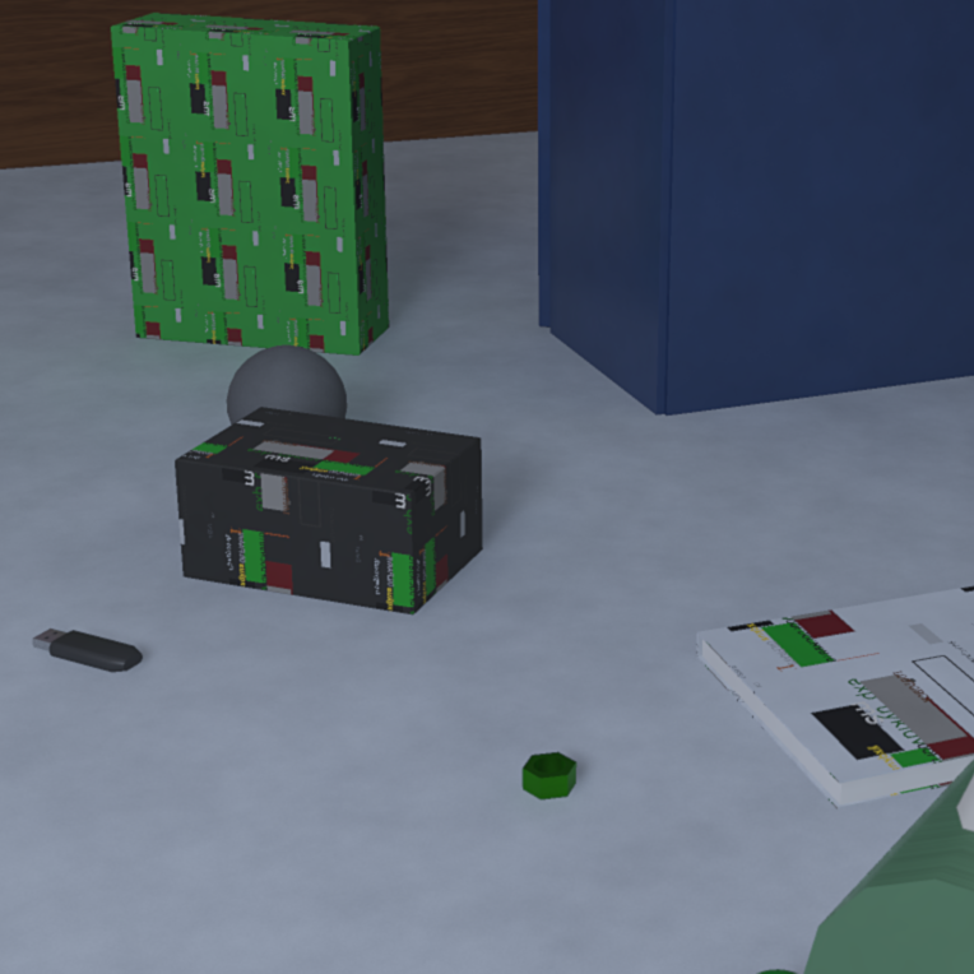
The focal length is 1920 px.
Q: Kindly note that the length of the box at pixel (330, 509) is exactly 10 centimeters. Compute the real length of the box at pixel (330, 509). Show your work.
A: Actual size ~ 10.0 cm (as stated)
No estimate is needed, so the answer is 10.0 cm.
